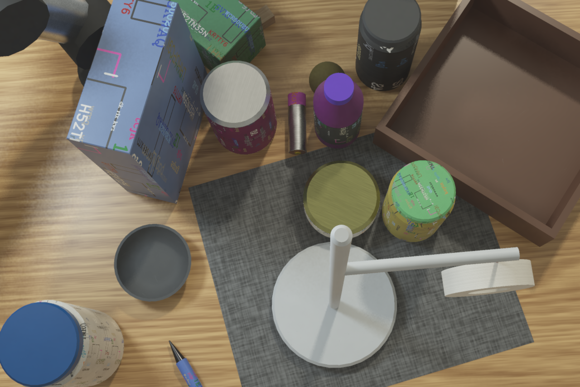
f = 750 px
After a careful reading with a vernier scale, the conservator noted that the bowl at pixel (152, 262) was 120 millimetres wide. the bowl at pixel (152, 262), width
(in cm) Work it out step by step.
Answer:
Physical size = 12.0 cm, as given
No estimate is needed, so the answer is 12.0 cm.
